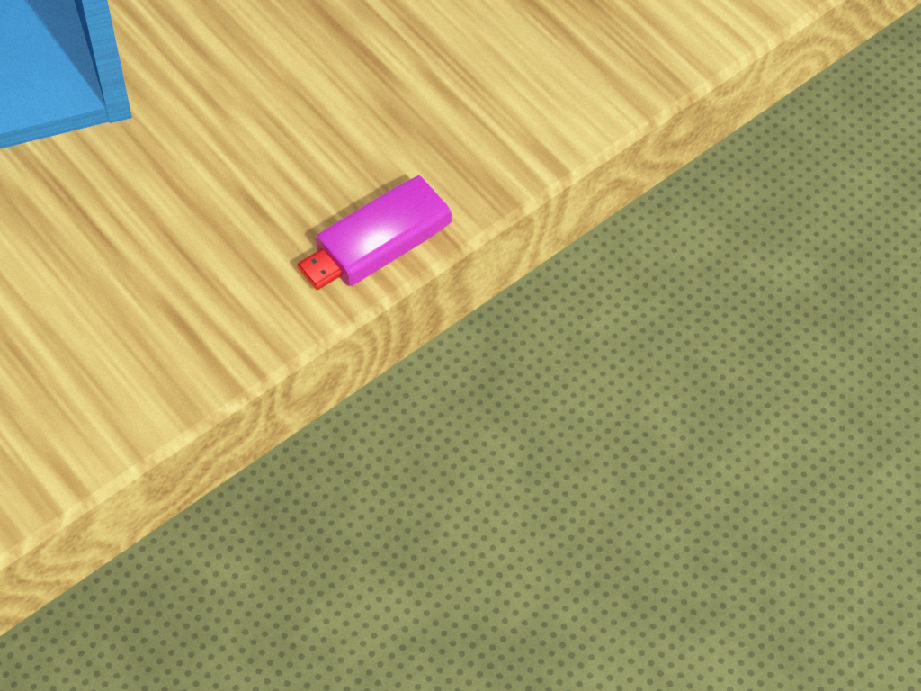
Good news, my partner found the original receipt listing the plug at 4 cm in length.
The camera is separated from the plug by 50 cm.
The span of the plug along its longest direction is 4 cm.
